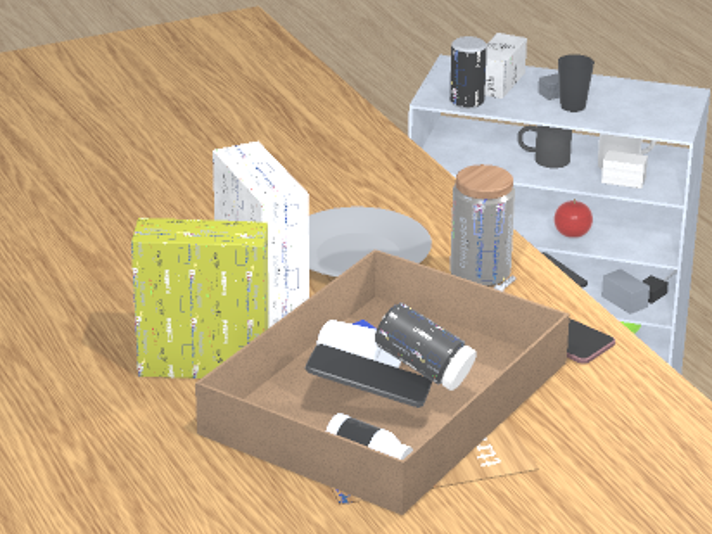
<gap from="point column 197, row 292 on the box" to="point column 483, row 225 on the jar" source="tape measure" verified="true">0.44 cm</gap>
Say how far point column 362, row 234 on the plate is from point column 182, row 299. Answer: ~0.45 m
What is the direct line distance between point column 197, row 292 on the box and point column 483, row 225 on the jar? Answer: About 0.44 m, going by the photo. Is 0.44 cm a typo?
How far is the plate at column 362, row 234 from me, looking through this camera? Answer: ~3.06 m
